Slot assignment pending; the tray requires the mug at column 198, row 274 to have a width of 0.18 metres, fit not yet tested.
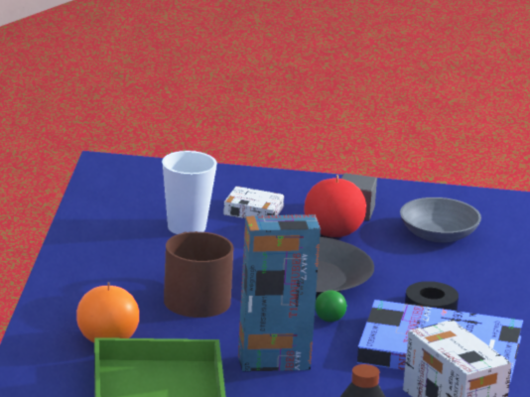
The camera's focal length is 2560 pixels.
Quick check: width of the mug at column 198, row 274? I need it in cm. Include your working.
Distance from the camera ≈ 321.3 cm
Endpoints: (165, 273), (232, 275)
Apparent span = √((232 - 165)² + (275 - 273)²) = 67 px
Physical span = distance from the camera · apparent span / focal length = 321.3 · 67 / 2560 = 8.4 cm
